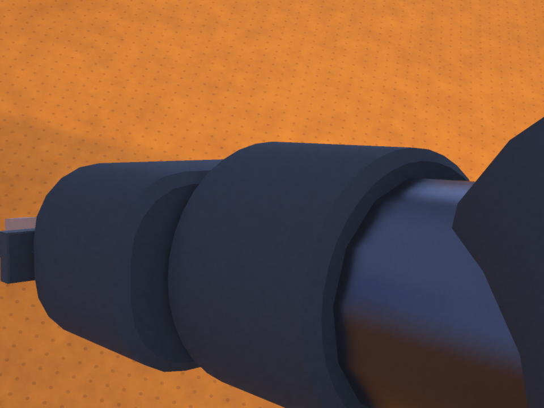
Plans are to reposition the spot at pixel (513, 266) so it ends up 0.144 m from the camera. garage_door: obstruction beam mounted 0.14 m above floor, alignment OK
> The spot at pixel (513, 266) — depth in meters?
0.138 m or so.
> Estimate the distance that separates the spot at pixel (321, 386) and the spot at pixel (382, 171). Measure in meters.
About 0.049 m.
